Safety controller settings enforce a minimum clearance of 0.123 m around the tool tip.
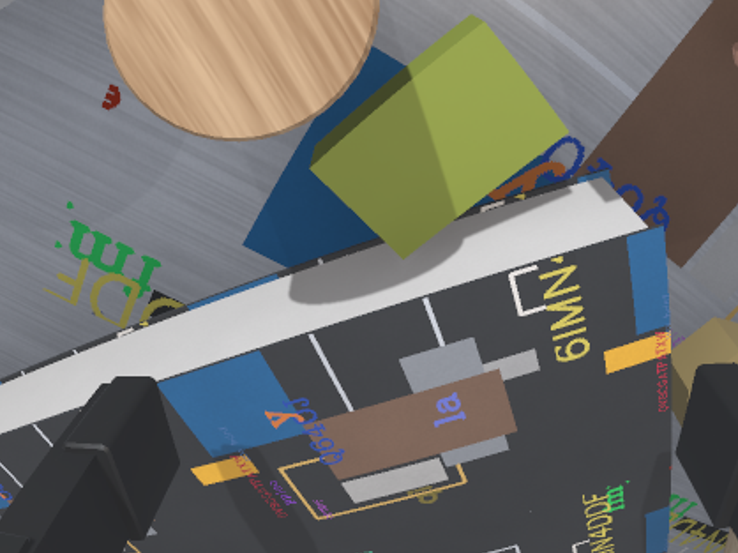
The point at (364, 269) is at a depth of 0.131 m.
